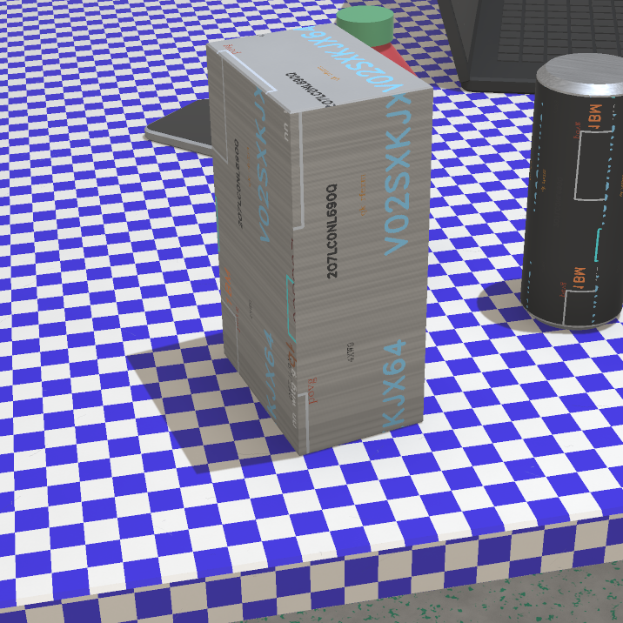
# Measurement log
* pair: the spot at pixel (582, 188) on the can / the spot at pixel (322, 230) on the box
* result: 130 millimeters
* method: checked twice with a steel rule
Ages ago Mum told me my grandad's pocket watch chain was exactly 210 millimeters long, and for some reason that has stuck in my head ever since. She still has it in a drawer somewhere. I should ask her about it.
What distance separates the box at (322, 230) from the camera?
The range from the camera to the box at (322, 230) is 415 millimeters.
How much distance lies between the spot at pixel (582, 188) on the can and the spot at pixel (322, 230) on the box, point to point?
Measured point to point, the spot at pixel (582, 188) on the can and the spot at pixel (322, 230) on the box are 130 millimeters apart.
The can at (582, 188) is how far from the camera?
Measured from the camera, the can at (582, 188) is 494 millimeters away.
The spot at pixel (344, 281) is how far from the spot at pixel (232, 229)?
Going straight from the spot at pixel (232, 229) to the spot at pixel (344, 281) covers 61 millimeters.
